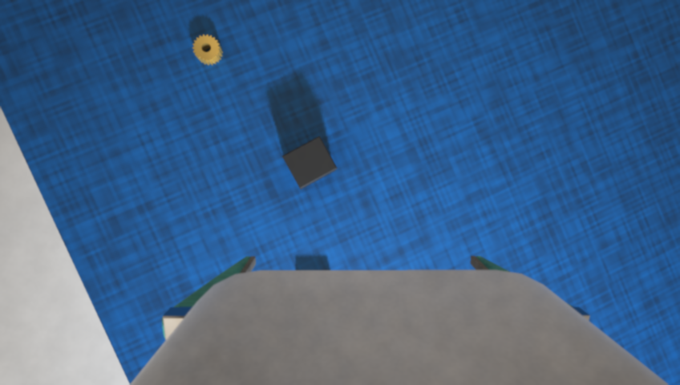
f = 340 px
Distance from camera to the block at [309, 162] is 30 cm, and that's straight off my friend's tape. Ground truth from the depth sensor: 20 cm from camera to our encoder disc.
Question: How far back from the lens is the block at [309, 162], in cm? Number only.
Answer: 30

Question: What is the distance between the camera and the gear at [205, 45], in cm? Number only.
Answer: 32

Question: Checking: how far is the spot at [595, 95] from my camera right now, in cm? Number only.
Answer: 36.5

